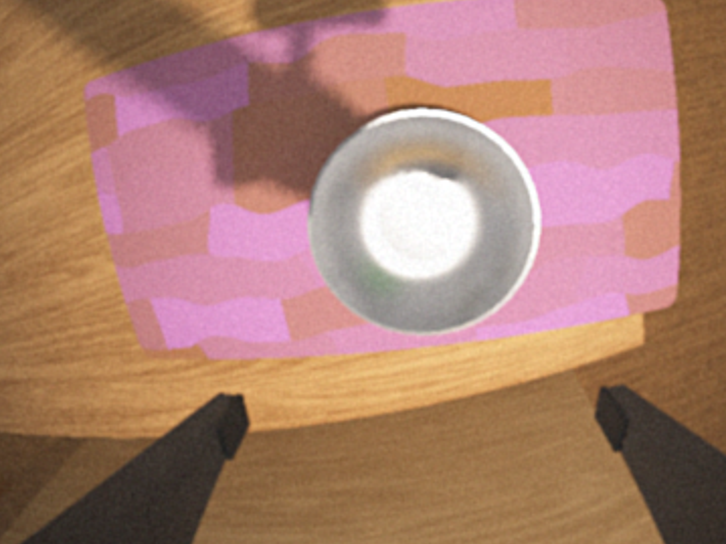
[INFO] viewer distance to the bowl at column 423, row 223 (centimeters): 38
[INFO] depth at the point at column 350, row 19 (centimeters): 33
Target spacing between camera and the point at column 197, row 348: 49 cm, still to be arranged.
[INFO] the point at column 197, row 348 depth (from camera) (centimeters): 46
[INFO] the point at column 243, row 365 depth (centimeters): 46
